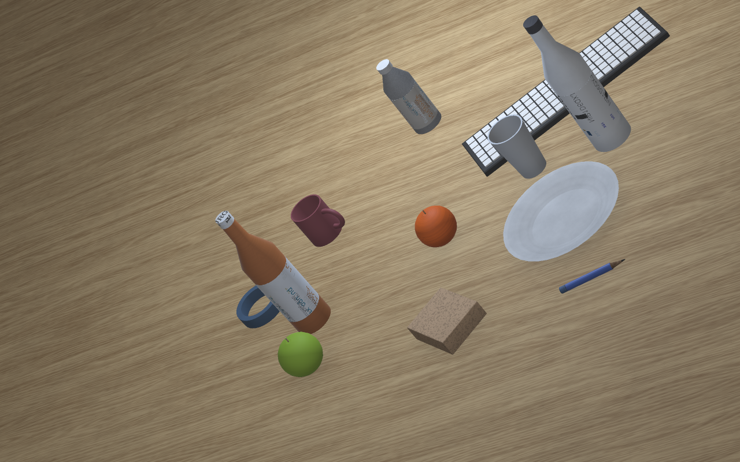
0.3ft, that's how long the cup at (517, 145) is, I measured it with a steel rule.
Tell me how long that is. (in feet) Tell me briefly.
Using the given value, 0.3ft.
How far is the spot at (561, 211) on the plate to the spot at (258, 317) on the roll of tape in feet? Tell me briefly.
1.6ft
